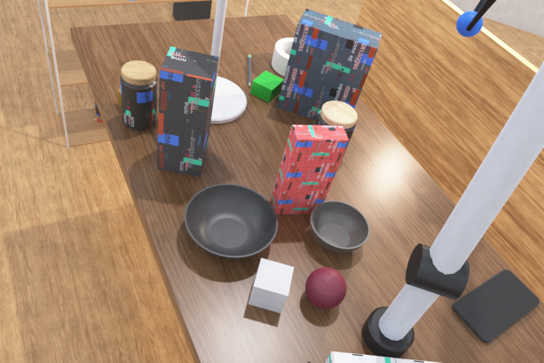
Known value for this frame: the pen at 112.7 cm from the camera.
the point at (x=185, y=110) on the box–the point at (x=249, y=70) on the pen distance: 40.1 cm
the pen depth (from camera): 112.7 cm
